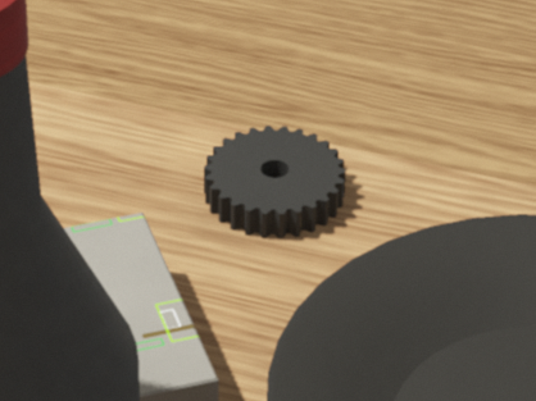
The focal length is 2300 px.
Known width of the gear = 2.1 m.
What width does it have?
It looks closer to 2.1in, so I'd double-check that 2.1 m.

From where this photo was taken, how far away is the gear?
35.3in

